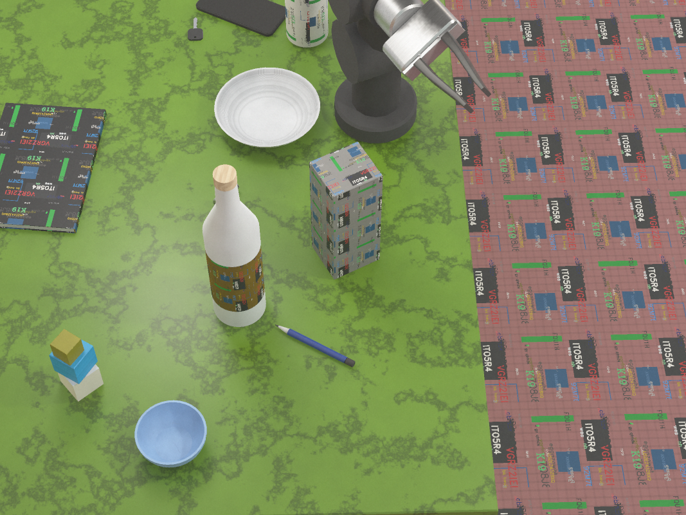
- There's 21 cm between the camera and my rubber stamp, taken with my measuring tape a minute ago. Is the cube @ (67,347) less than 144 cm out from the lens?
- no
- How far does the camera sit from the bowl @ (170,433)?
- Depth: 175 cm.
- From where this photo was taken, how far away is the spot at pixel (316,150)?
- I'd say 204 cm.
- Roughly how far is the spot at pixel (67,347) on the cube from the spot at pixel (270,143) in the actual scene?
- I get 51 cm.
